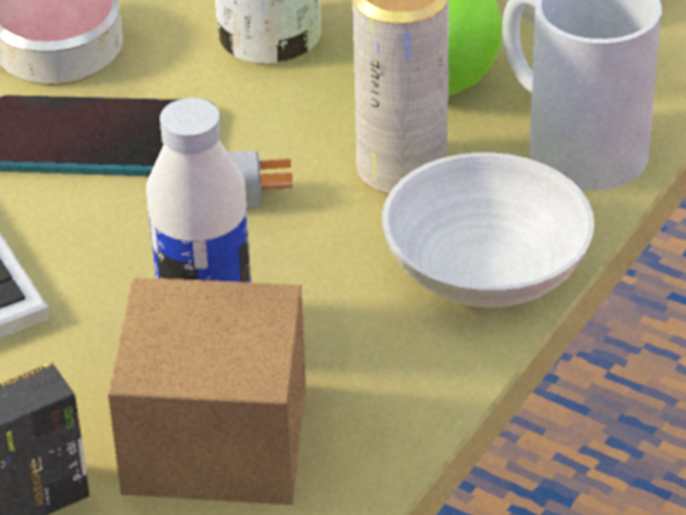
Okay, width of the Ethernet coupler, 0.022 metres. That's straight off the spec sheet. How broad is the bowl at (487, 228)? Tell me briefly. roughly 0.114 metres
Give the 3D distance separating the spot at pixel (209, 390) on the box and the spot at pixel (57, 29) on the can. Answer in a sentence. My estimate is 0.38 metres.
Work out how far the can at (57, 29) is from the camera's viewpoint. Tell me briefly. Maybe 1.368 metres.
